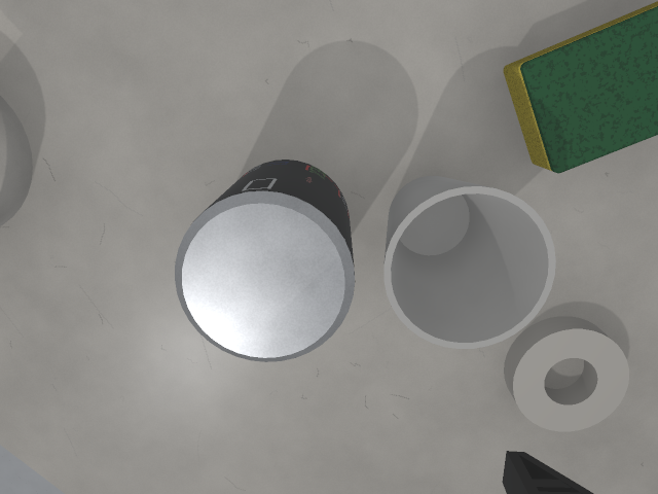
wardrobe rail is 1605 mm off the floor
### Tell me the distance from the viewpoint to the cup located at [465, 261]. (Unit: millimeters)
About 304 mm.

